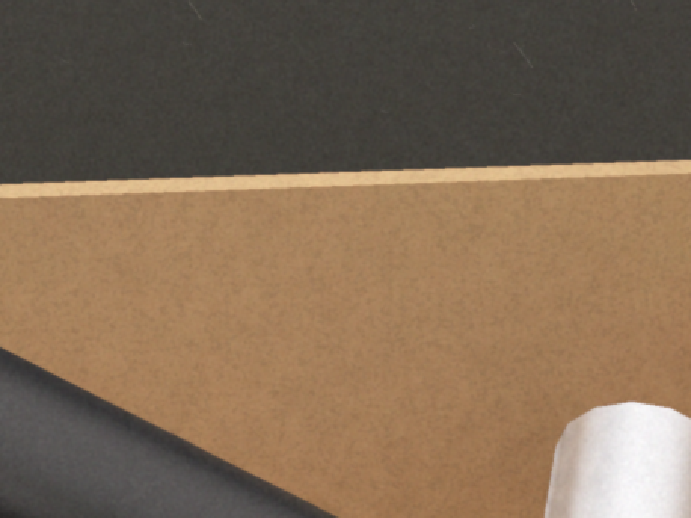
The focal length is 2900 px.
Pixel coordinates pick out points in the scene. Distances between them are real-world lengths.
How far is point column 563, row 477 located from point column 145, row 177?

Approximately 51.2 centimeters.

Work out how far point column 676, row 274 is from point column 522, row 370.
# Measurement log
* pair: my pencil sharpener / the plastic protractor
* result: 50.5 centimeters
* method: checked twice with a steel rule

Approximately 3.1 centimeters.

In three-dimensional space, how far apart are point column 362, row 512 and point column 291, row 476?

Approximately 1.5 centimeters.

